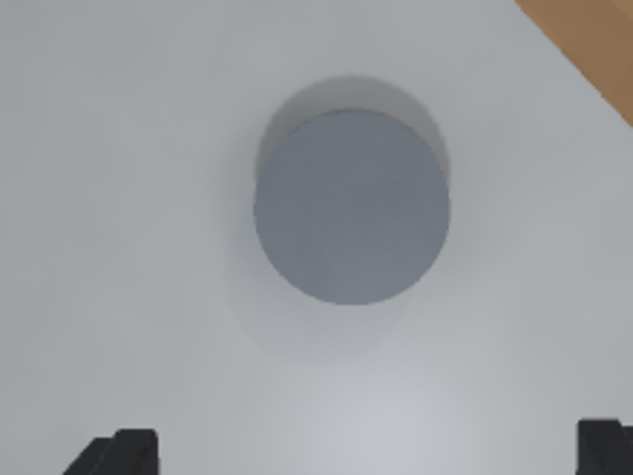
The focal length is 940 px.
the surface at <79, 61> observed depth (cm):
28.3
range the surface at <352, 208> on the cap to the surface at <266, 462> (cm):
9.2
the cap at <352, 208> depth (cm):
27.1
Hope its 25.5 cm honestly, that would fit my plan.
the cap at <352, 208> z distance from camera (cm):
27.1
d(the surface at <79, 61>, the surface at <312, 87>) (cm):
7.1
